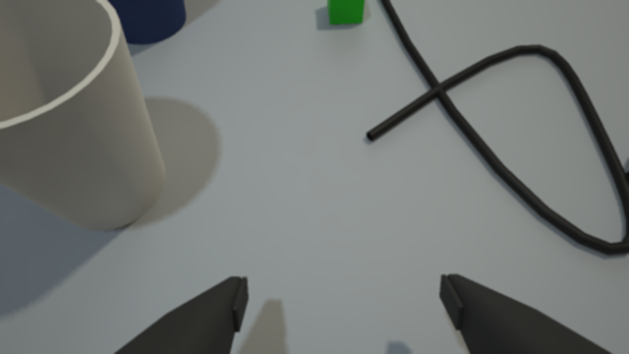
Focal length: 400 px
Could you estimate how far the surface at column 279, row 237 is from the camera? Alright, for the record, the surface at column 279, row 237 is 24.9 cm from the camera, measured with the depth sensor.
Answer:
24.9 cm.
